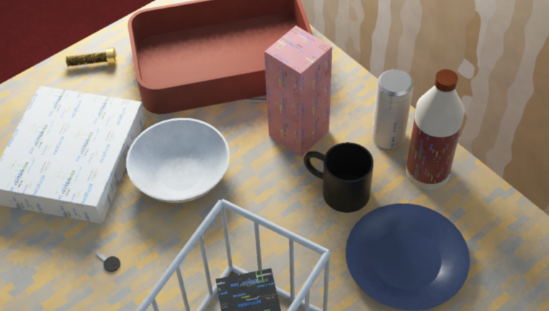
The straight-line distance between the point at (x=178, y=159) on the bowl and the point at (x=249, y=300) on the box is 35.3 cm.
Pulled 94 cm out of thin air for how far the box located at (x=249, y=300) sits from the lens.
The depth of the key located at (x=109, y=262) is 118 cm.
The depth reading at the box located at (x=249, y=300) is 100.6 cm.
